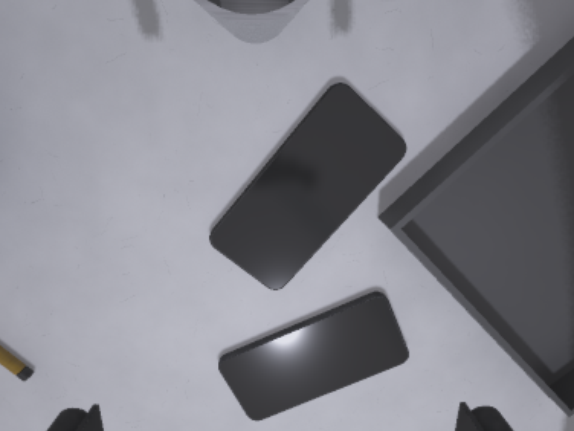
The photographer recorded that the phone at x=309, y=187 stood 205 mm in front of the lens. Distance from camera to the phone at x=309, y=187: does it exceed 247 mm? No.
